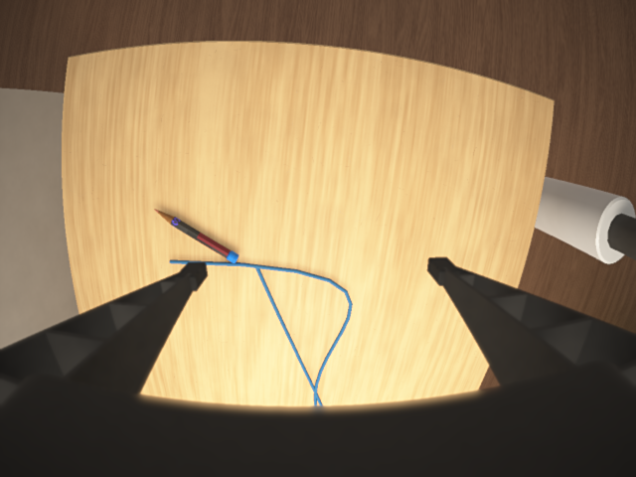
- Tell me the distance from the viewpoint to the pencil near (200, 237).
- It's about 0.312 m away.
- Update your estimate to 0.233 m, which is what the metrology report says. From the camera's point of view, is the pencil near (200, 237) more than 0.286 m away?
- No.
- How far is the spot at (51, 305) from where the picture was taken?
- Depth: 0.463 m.
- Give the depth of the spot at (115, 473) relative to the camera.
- It's 0.016 m away.
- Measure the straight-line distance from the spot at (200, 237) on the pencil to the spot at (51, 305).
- 0.485 m
